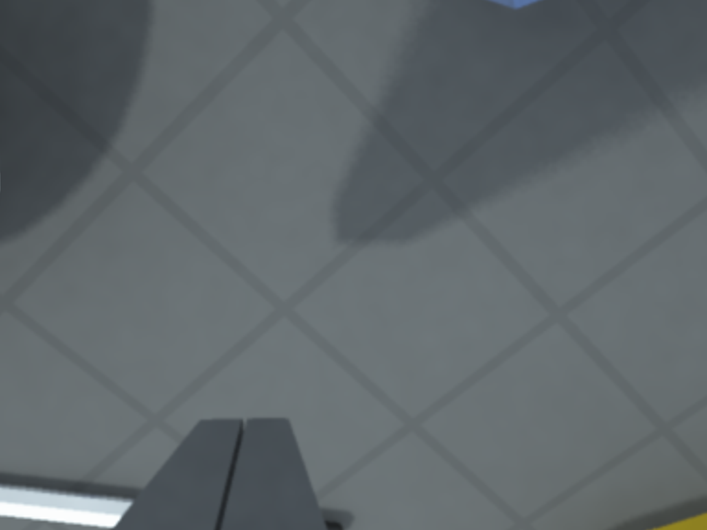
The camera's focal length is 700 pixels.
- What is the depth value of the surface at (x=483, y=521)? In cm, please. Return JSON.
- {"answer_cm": 18.9}
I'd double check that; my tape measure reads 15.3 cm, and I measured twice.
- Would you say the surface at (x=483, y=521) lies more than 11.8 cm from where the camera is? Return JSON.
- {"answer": true}
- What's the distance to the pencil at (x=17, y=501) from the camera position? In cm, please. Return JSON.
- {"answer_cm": 14.2}
